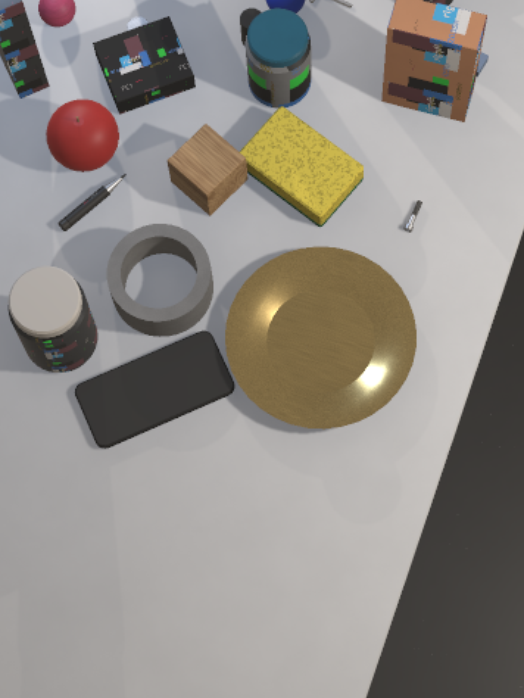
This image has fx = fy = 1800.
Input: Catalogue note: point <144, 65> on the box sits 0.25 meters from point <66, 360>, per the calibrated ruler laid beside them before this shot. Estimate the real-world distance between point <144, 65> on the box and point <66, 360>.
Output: The answer is 0.25 meters.
